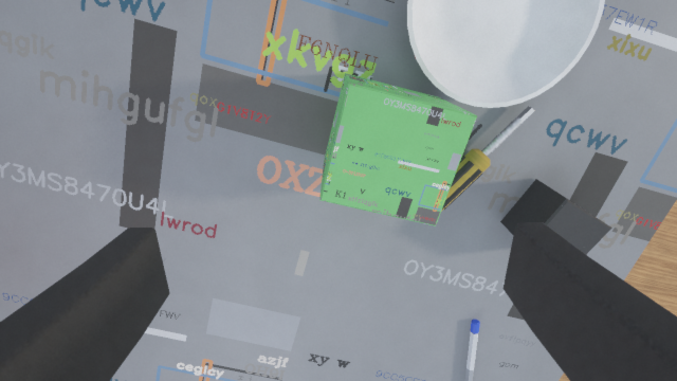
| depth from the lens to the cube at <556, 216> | 9.7 in |
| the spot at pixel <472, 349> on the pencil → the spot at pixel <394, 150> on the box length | 9.1 in |
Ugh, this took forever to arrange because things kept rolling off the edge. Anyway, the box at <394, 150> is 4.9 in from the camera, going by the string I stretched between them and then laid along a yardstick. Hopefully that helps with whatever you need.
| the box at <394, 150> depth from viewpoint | 4.9 in |
